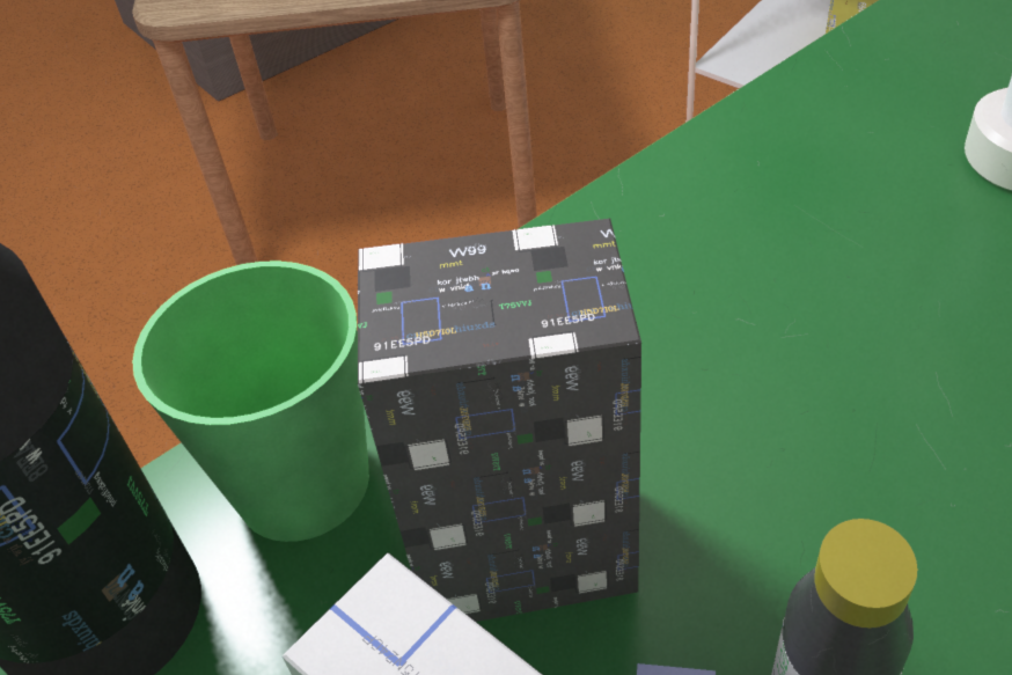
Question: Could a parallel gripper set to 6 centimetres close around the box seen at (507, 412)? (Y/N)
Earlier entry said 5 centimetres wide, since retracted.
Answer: N

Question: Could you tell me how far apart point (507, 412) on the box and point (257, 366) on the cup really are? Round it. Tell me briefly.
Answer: Somewhere around 18 centimetres.

